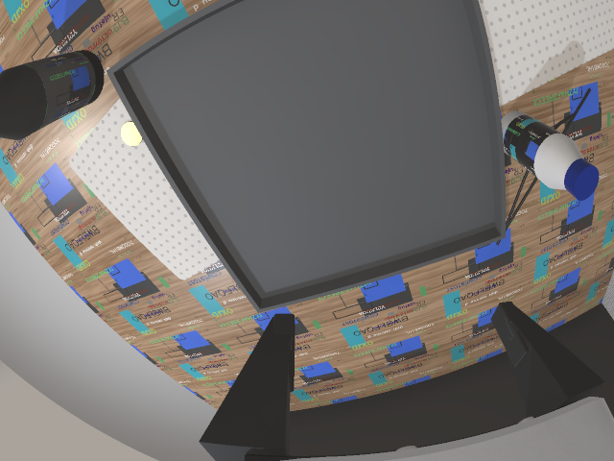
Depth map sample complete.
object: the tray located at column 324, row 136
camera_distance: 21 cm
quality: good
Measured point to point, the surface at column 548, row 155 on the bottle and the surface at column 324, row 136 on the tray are 15 cm apart.
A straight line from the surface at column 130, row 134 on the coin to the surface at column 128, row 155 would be 1.9 cm long.
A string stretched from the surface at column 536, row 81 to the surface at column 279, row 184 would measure 22.1 cm.
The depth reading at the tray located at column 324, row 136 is 21 cm.
